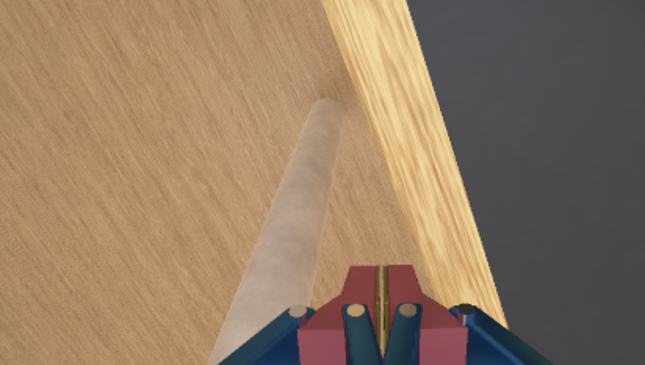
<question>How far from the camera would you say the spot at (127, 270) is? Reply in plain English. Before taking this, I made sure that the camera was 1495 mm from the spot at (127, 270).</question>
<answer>That's 1495 mm.</answer>
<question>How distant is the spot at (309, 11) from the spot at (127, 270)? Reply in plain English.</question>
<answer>927 mm</answer>
